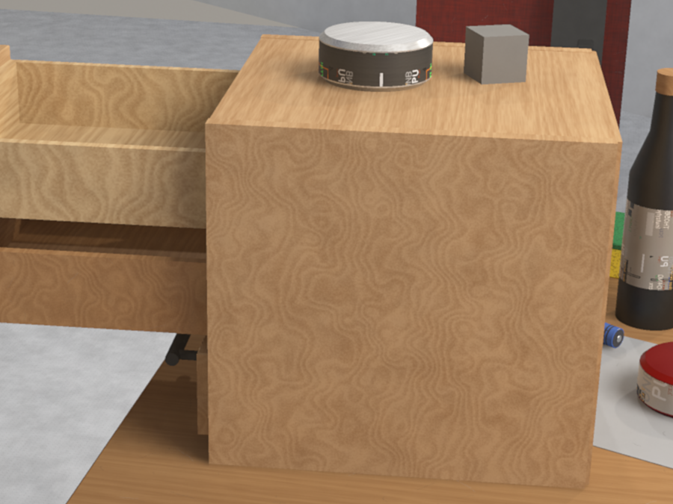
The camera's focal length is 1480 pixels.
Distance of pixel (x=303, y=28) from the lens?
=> Estimated at 5.904 m.
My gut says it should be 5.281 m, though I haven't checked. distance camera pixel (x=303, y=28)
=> The depth is 5.904 m.
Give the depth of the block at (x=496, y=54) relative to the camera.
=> Its depth is about 1.097 m.
